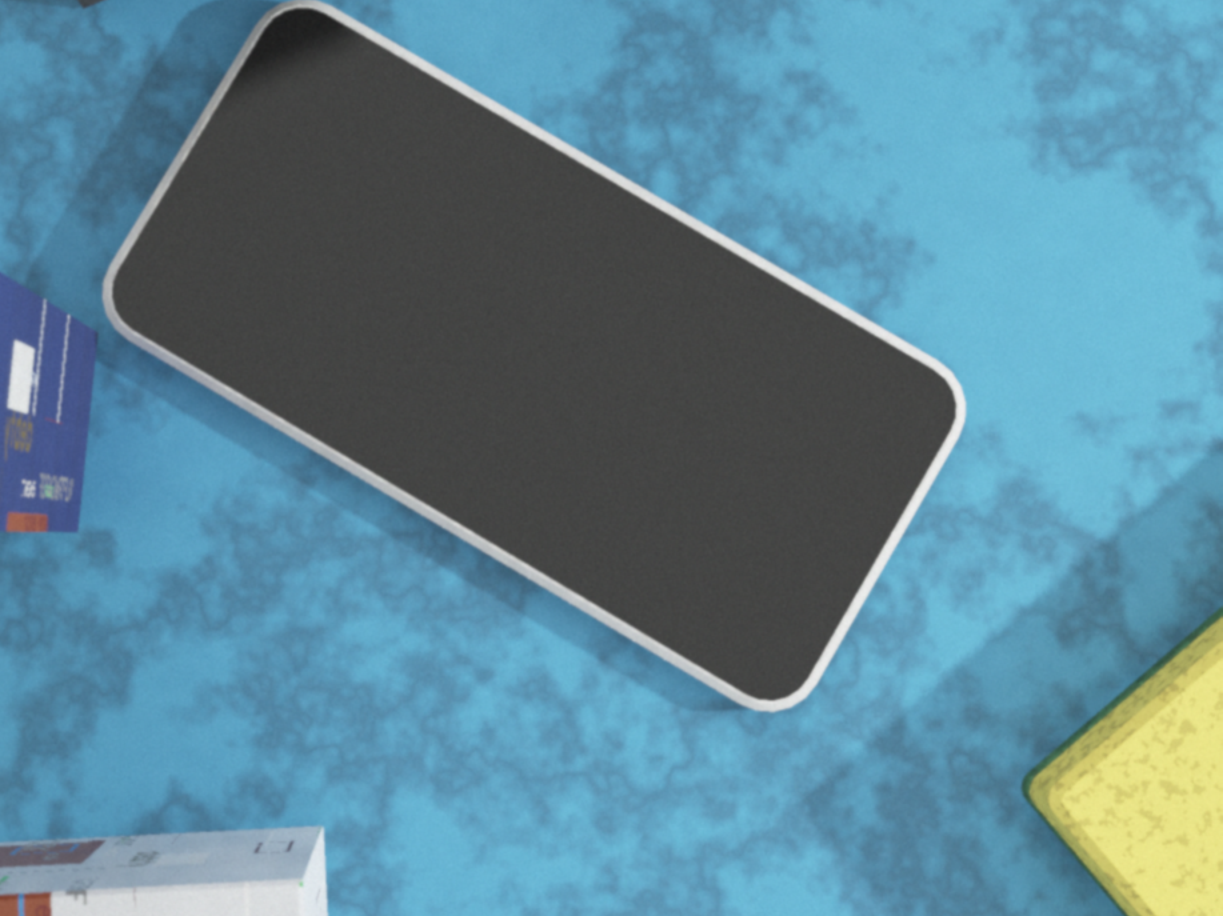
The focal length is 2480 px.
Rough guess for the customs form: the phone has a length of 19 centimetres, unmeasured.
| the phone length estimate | 16 centimetres. |
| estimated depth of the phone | 48 centimetres. |
